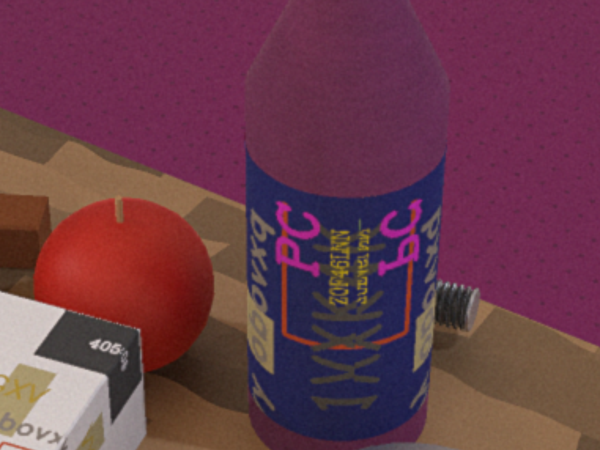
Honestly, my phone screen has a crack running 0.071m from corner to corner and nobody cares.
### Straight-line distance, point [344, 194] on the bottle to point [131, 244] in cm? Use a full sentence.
Taking depth into account, point [344, 194] on the bottle and point [131, 244] are 10.7 centimetres apart.

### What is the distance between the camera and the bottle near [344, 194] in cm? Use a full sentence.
The depth of the bottle near [344, 194] is 56 centimetres.

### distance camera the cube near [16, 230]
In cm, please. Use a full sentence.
The camera depth at the cube near [16, 230] is 70.4 centimetres.

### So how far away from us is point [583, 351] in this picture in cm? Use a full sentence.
The z-distance from the camera to point [583, 351] is 68.3 centimetres.

